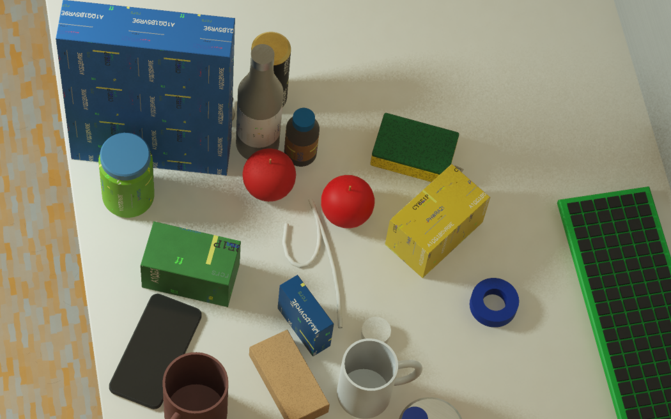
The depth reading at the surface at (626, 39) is 2.7 meters.
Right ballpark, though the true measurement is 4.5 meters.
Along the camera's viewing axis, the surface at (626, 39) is 4.5 meters out.
